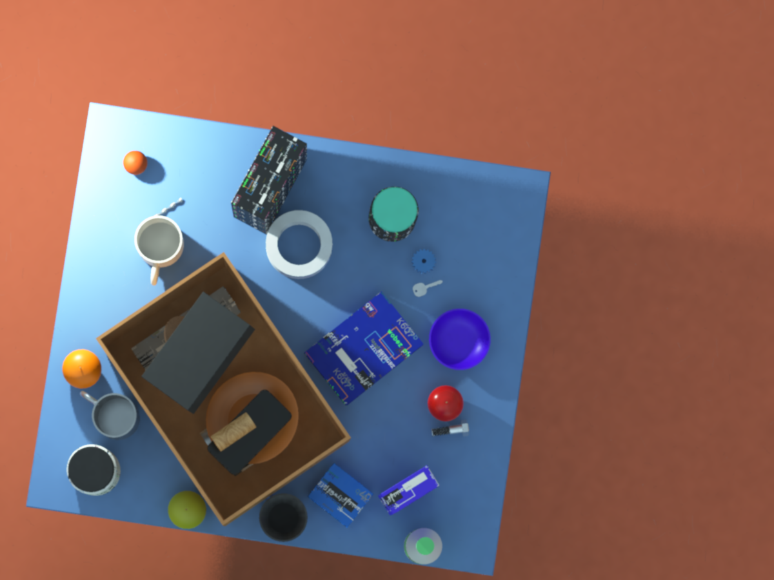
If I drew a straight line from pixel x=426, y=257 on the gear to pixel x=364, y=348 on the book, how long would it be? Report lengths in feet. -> 0.6
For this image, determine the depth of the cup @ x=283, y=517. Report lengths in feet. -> 16.3
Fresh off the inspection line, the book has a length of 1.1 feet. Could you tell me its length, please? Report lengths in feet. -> 1.1
